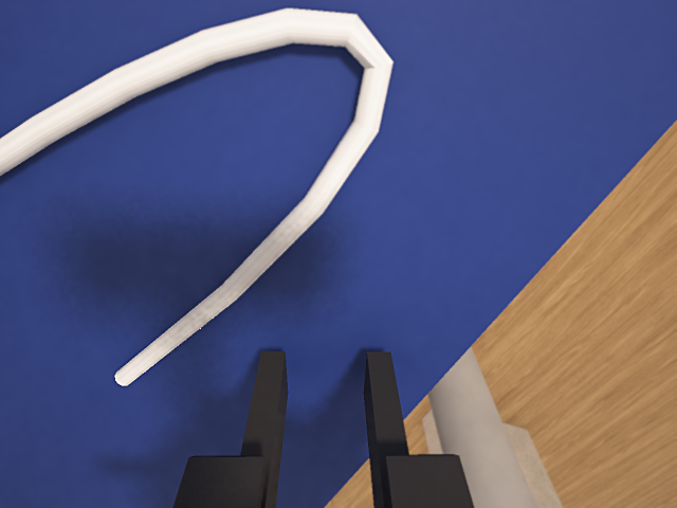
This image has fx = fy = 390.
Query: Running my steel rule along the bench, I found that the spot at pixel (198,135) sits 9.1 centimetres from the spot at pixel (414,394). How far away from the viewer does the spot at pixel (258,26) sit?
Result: Approximately 6 centimetres.
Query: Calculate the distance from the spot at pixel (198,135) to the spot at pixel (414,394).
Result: 9.1 centimetres.
